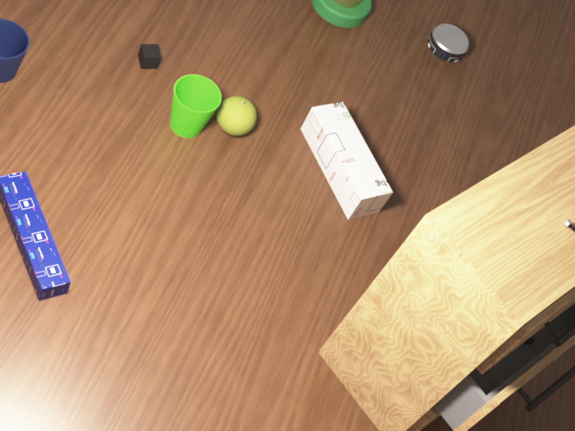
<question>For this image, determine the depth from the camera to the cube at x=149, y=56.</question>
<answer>1.82 m</answer>
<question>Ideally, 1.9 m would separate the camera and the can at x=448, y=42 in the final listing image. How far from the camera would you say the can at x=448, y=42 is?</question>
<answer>2.09 m</answer>
